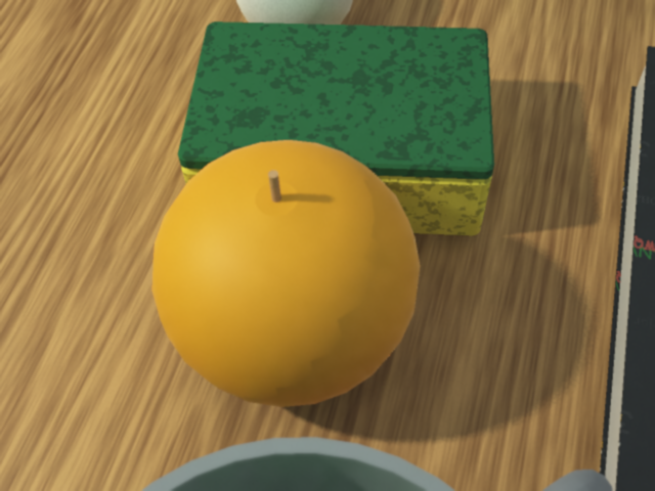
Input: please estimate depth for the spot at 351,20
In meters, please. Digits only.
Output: 0.356
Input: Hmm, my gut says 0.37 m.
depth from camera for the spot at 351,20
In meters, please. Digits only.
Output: 0.356
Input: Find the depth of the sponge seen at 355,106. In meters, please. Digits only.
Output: 0.274
